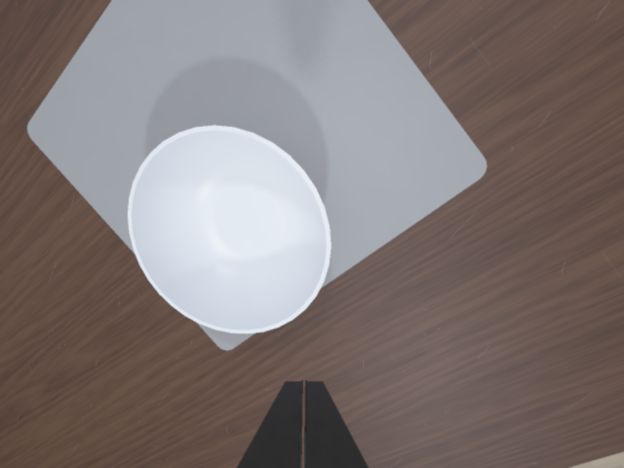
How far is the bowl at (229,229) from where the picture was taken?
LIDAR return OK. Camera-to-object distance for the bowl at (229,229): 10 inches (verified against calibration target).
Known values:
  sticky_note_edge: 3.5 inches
10 inches.
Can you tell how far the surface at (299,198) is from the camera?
8.9 inches.
